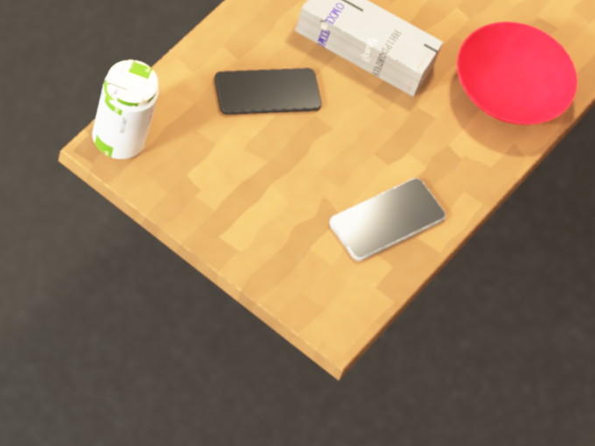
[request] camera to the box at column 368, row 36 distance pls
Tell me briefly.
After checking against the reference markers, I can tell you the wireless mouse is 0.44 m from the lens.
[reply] About 3.79 m.
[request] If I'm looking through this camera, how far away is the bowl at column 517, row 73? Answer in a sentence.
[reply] The bowl at column 517, row 73 sits about 3.87 m away.
